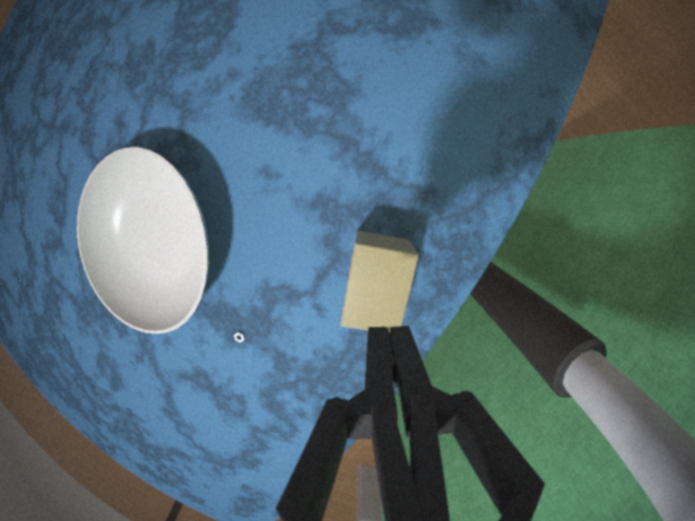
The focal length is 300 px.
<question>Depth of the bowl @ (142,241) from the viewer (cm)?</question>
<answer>27.8 centimetres.</answer>
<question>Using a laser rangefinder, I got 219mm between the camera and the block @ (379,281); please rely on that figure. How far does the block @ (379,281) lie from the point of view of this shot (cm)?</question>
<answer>21.9 centimetres.</answer>
